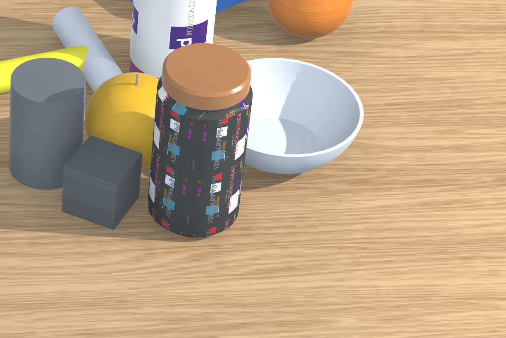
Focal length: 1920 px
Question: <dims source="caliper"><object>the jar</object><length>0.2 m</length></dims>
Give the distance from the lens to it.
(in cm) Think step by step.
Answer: Real span = 20.0 cm (your figure)
Opposite edges: (187, 236), (210, 43)
Apparent span = √((210 - 187)² + (236 - 43)²) = 194 px
Depth = focal length · real span / apparent span = 1920 · 20.0 / 194 = 197.9 cm
